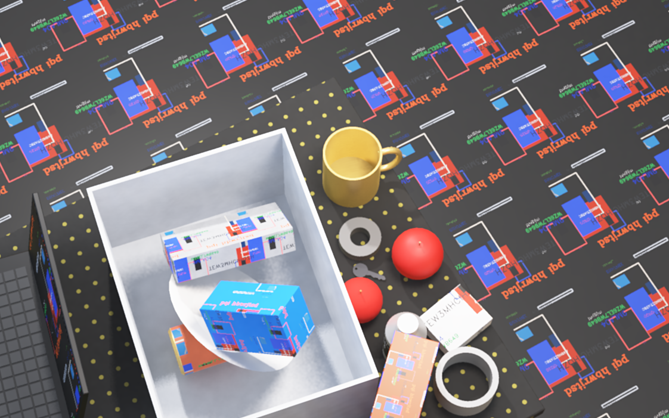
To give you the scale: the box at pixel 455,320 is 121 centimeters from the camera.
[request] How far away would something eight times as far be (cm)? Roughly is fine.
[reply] 968
